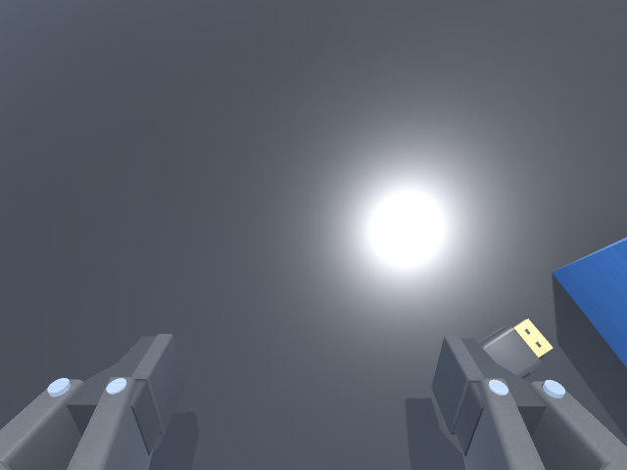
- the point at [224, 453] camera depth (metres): 0.14
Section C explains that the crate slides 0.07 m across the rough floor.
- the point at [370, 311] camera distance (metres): 0.153
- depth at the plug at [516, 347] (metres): 0.13
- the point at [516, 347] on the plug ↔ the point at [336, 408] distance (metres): 0.083
